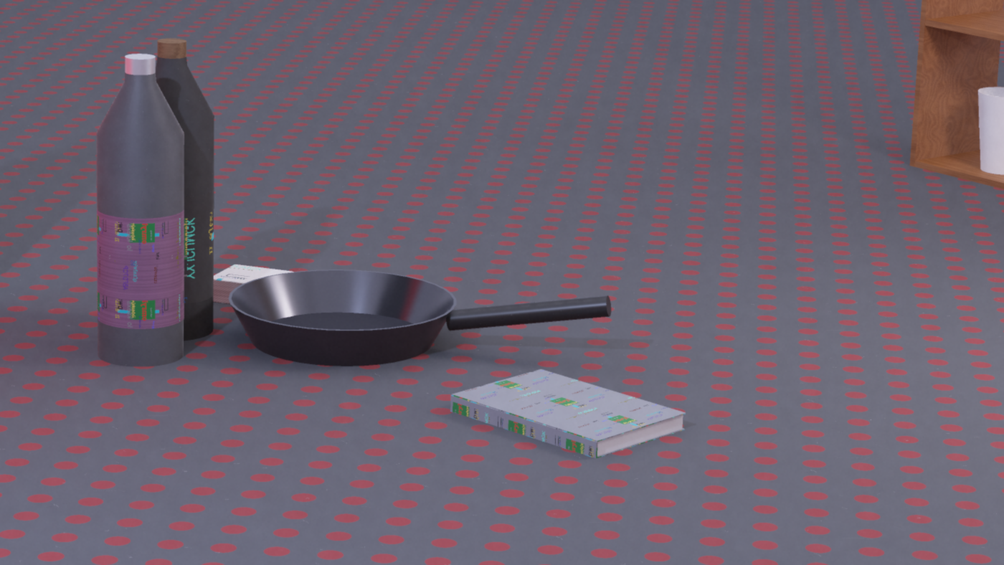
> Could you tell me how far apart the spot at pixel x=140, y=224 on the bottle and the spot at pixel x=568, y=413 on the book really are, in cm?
48
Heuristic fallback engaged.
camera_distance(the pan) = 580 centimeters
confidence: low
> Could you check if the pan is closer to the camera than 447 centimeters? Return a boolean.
True
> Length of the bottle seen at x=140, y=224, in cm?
32
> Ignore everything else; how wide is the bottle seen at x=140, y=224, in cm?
9
